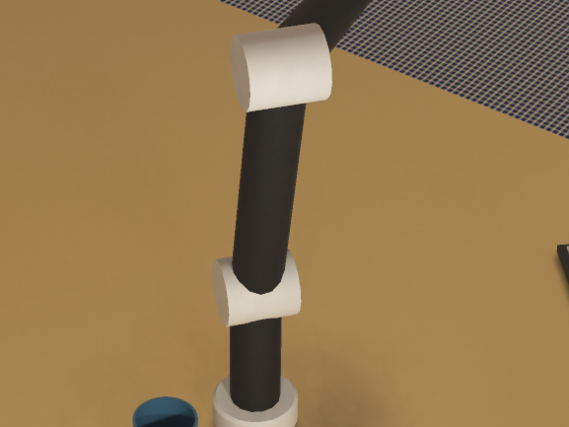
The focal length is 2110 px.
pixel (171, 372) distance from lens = 250 centimetres
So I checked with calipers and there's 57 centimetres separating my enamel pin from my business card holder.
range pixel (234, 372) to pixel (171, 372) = 15 centimetres
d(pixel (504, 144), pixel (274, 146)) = 84 centimetres
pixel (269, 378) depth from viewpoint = 237 centimetres
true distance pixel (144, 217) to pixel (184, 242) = 7 centimetres
